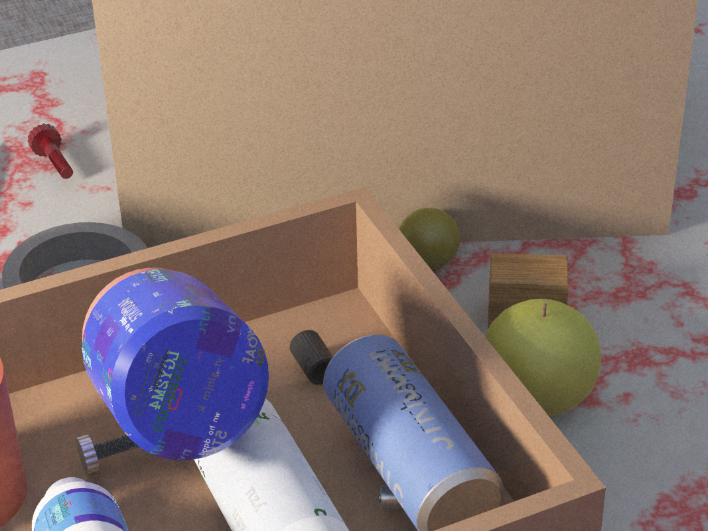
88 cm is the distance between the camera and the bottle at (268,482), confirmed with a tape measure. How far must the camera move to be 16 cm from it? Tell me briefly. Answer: Going by the figure you gave, it's 72 cm.
